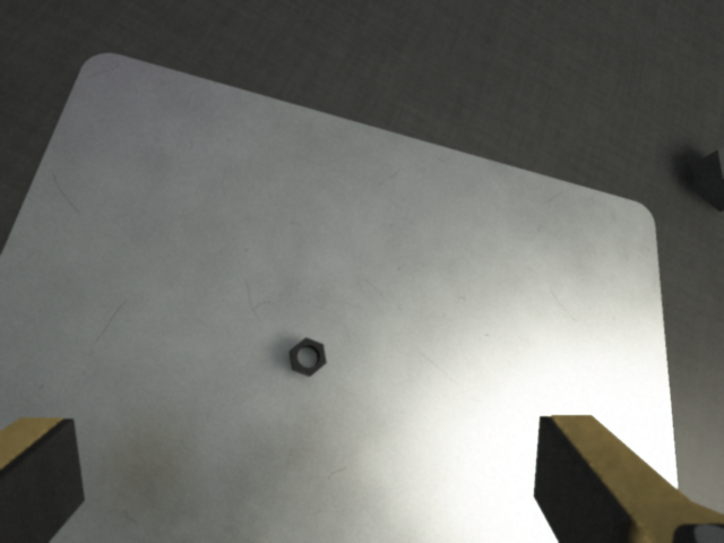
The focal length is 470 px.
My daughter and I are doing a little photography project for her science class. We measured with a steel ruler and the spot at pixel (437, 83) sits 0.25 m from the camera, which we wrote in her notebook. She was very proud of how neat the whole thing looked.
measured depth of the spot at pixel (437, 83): 0.25 m
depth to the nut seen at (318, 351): 0.18 m
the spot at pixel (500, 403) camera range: 0.2 m
